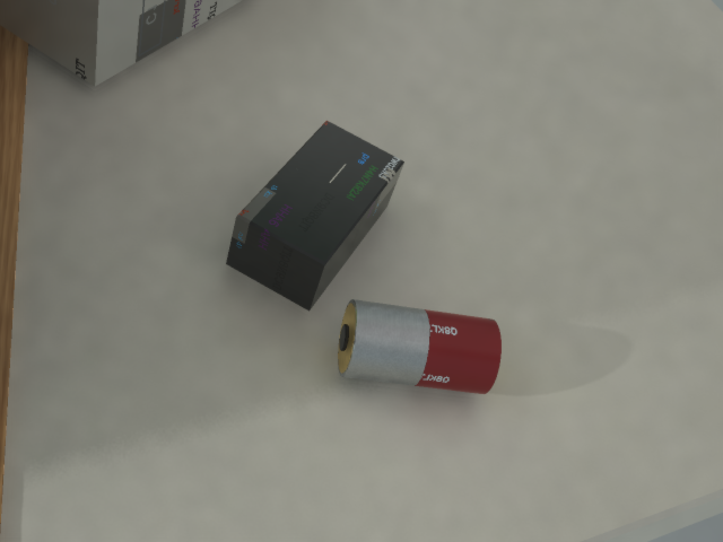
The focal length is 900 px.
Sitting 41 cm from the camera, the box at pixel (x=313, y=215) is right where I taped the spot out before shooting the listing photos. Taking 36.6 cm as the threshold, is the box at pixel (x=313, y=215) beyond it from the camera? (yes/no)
yes
